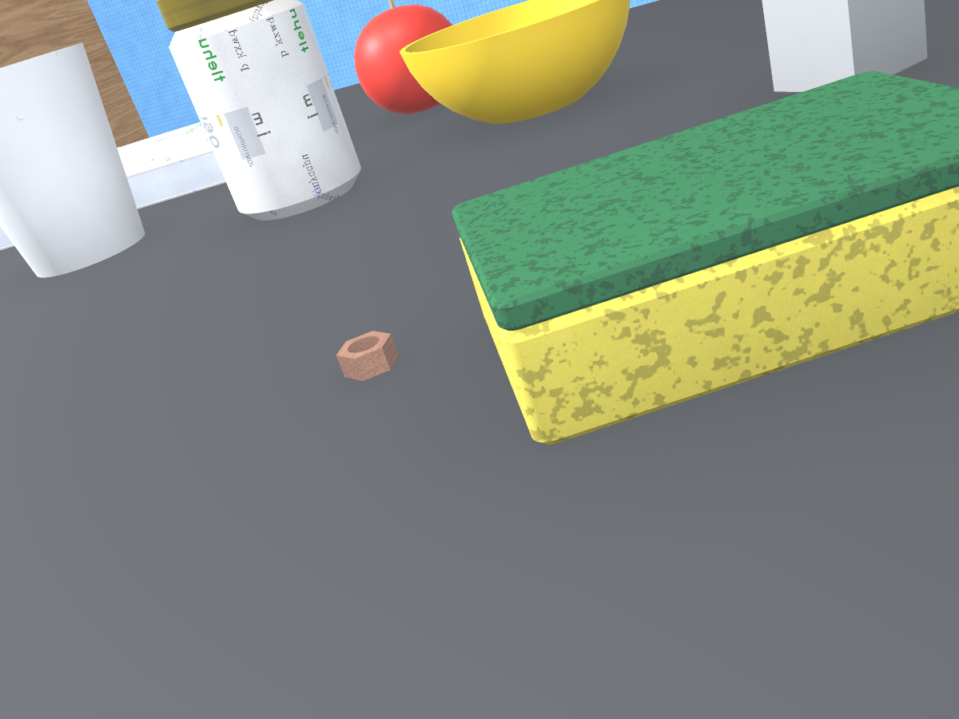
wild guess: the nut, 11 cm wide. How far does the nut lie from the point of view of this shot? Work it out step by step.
Real size ≈ 1.5 cm
Endpoints: (340, 366), (394, 345)
Apparent size = sqrt((394 - 340)^2 + (366 - 345)^2) = 58 px
Focal length ≈ 870 px
Depth = focal length * real size / apparent size = 870 * 1.5 / 58 = 22.5 cm
